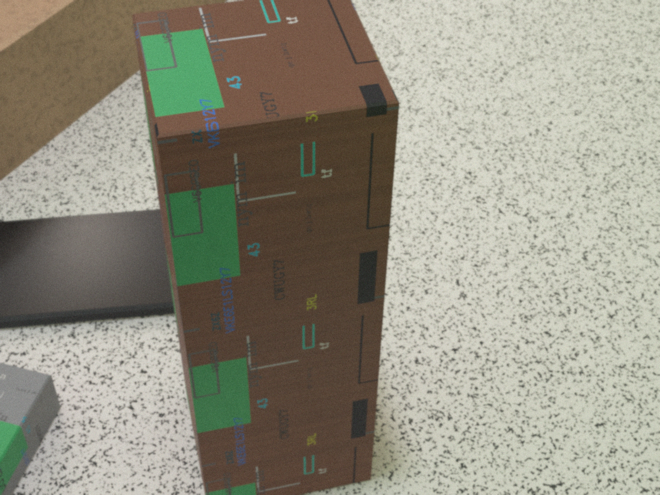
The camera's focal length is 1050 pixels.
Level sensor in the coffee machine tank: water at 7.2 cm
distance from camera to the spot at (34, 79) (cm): 59
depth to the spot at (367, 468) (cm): 45
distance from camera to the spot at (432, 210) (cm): 58
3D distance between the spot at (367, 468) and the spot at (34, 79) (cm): 29
